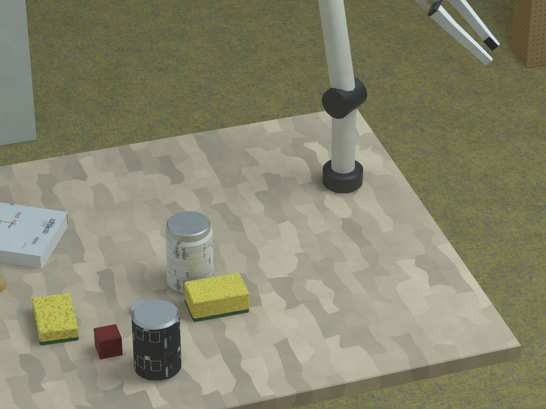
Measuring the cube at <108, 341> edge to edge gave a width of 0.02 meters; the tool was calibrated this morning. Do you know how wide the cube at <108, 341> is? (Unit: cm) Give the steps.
True size ≈ 2.0 cm, as given
No estimate is needed, so the answer is 2.0 cm.
